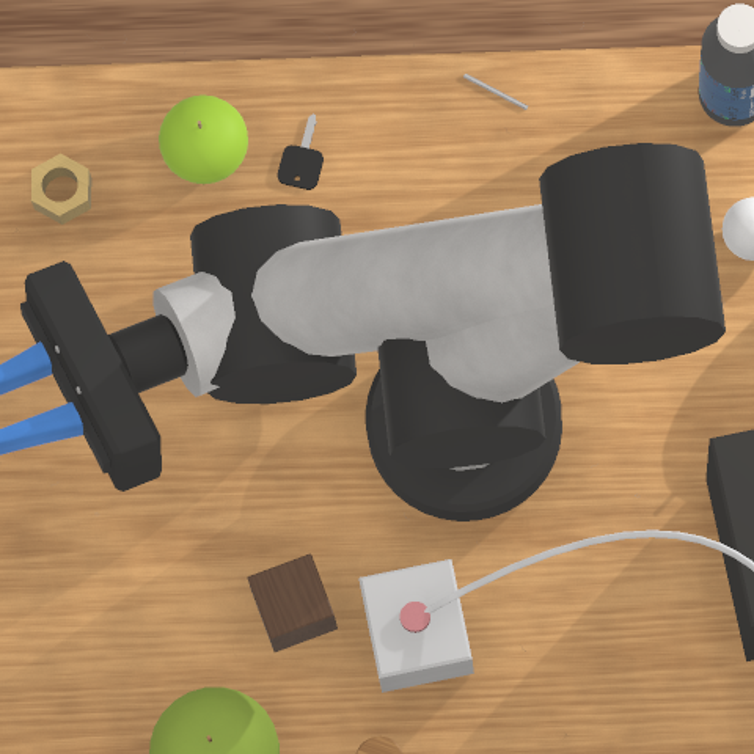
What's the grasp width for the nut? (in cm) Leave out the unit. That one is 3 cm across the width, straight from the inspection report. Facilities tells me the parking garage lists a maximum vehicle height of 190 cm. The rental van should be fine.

3

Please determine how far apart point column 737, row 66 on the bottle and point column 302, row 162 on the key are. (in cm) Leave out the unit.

24

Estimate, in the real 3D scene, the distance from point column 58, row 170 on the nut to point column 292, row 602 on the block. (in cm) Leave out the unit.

27

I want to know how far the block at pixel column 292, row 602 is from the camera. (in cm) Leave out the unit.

245

